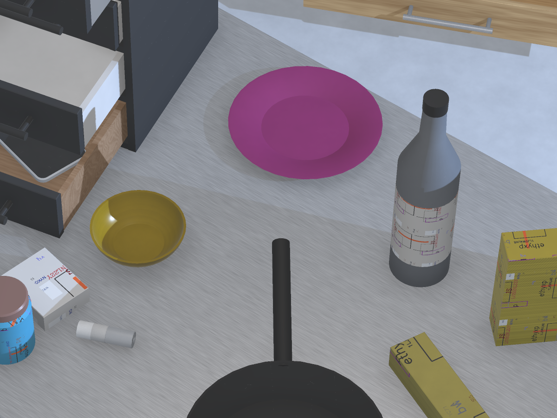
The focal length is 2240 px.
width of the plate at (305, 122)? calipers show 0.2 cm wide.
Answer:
It looks closer to 0.2 meters, so I'd double-check that 0.2 cm.
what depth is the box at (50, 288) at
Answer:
2.74 meters
